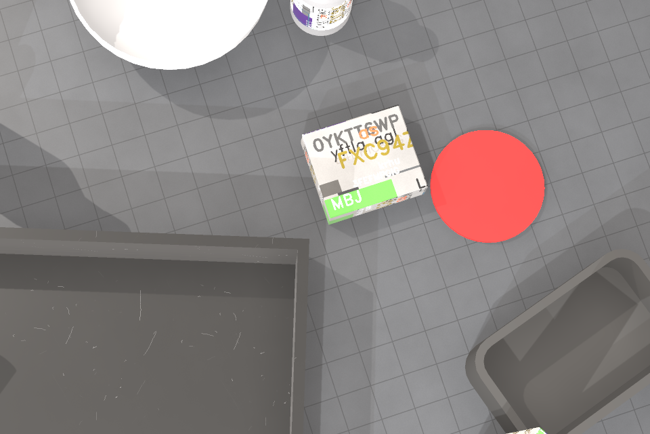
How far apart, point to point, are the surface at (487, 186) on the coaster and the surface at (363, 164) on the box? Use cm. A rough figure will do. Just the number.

11

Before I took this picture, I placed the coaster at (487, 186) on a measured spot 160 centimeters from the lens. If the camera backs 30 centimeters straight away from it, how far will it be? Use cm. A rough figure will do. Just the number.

190

